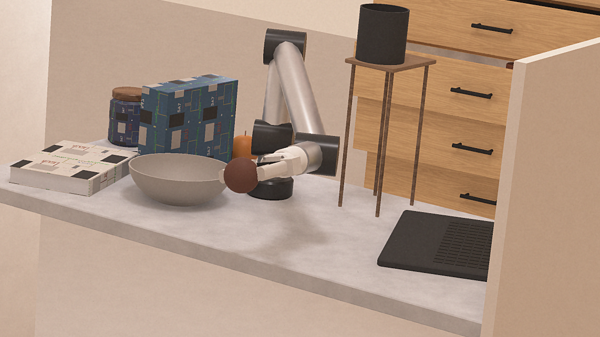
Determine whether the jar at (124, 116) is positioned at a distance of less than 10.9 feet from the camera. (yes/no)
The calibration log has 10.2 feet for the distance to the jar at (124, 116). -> yes
